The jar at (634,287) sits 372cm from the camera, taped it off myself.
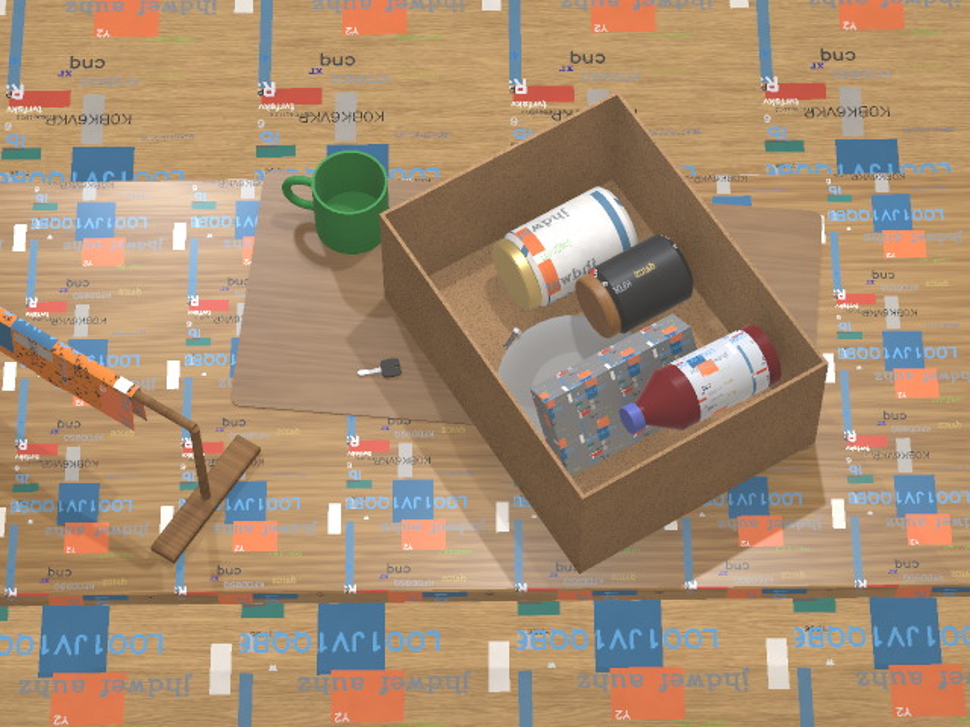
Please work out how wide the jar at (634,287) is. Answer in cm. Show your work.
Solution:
Distance ≈ 372.0 cm (as stated)
Edge pixels: (617, 254), (651, 317)
Size in pixels = sqrt((651 - 617)^2 + (317 - 254)^2) = 72 px
Focal length ≈ 3270 px
Physical size = distance * size in pixels / focal length = 372.0 * 72 / 3270 = 8.2 cm
